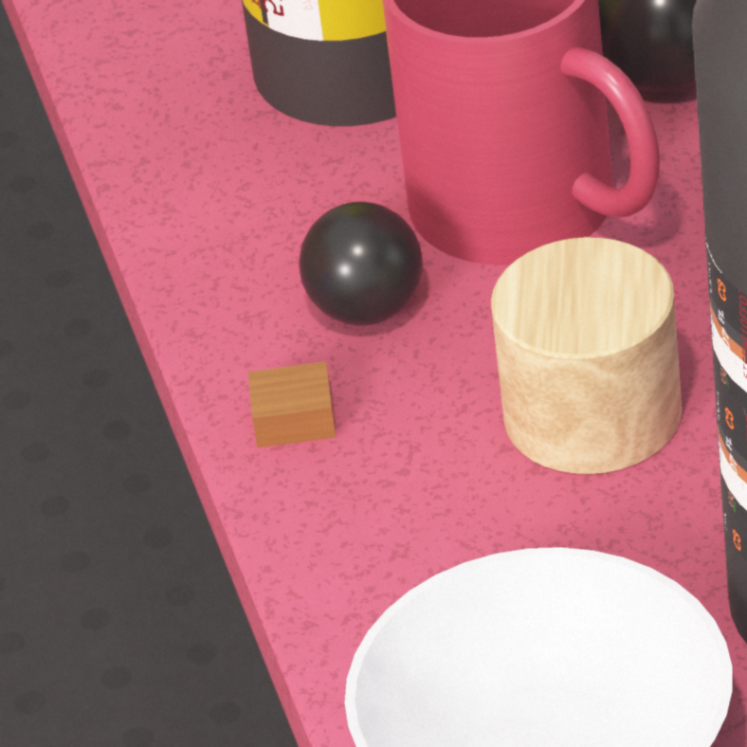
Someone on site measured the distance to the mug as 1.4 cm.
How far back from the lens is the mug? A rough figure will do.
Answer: 1.4 cm can't be right. It looks like about 1.4 metres.
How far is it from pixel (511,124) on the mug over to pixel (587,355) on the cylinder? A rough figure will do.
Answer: 0.1 metres
